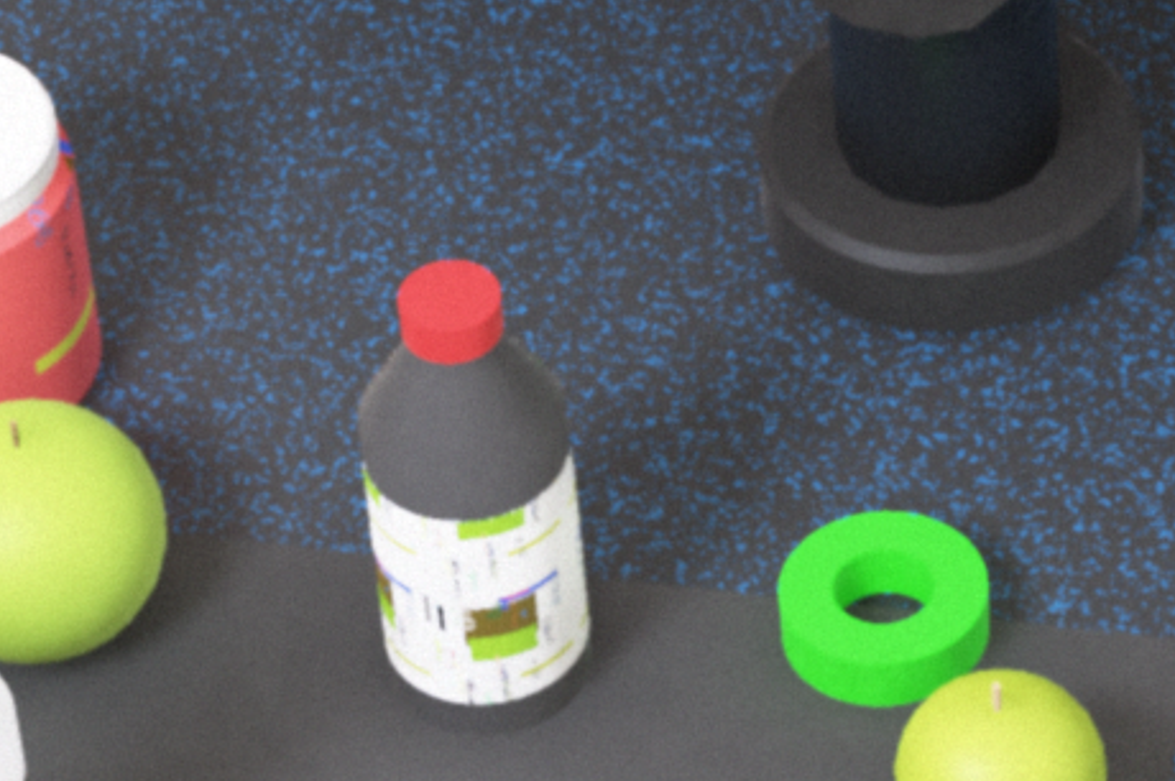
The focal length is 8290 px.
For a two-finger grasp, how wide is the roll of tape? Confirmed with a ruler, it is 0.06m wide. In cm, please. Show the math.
Actual size ≈ 6.0 cm, as given
There's nothing to calculate: the width is 6.0 cm.
